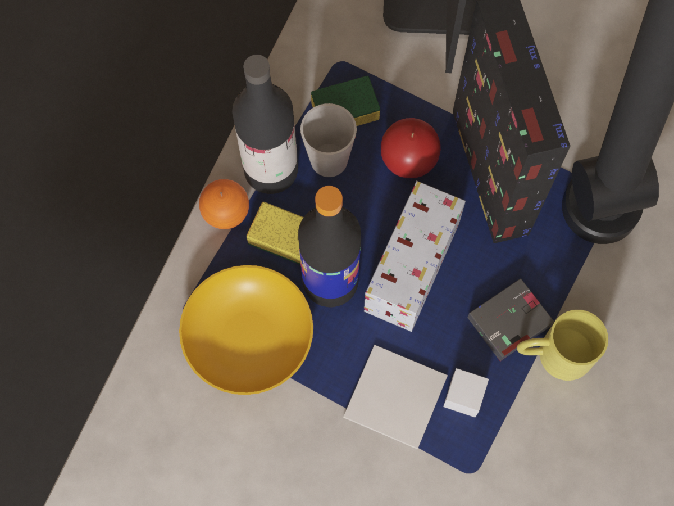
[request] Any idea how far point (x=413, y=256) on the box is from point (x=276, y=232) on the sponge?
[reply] 0.2 m
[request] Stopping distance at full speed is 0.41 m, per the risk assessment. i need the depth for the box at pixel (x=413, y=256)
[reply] 1.47 m
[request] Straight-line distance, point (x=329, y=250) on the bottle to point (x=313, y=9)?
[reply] 0.49 m
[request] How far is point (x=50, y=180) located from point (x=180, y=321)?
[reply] 1 m
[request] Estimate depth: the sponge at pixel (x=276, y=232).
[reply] 1.54 m
